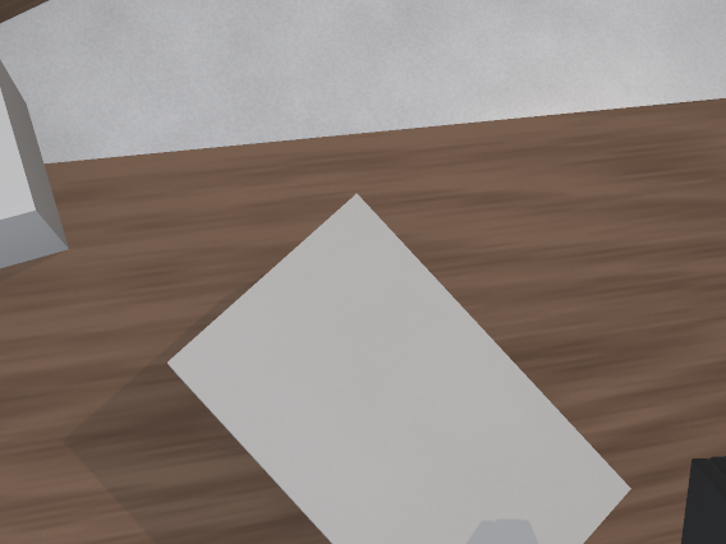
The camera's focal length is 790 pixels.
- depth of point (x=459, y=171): 7.9 in
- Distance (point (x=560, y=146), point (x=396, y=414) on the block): 3.9 in
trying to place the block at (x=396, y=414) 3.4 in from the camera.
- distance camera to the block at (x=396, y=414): 5.6 in
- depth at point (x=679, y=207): 8.3 in
